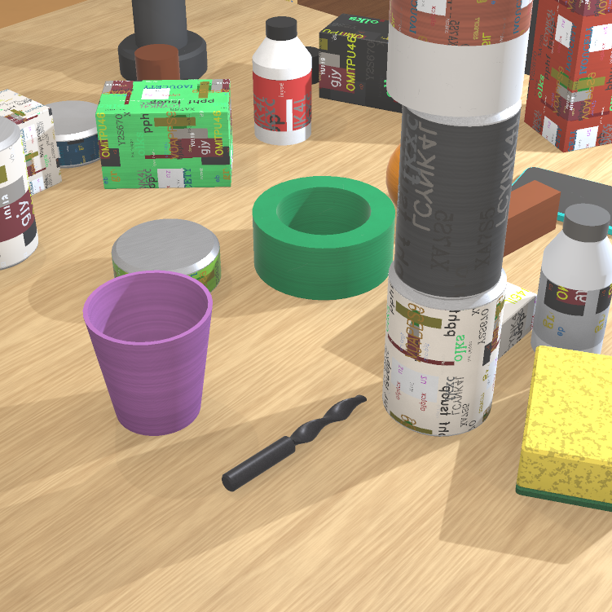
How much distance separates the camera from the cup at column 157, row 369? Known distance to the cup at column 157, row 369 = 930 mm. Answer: 930 mm
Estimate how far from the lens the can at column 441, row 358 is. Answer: 930 mm
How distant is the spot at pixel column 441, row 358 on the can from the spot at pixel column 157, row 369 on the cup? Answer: 246 mm
